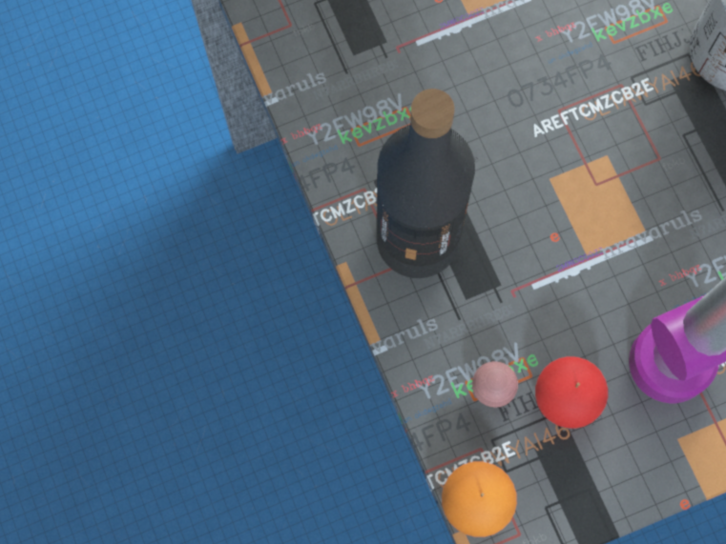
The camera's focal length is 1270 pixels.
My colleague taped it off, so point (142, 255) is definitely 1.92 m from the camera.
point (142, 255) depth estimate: 1.92 m
